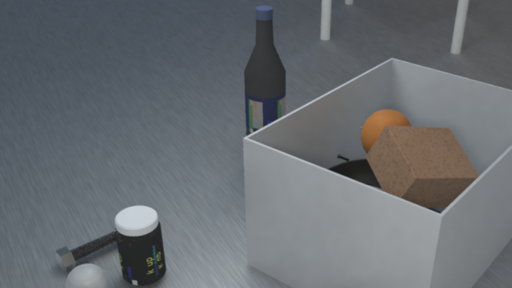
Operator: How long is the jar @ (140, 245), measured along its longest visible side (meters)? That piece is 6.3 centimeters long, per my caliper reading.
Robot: 0.063 metres.
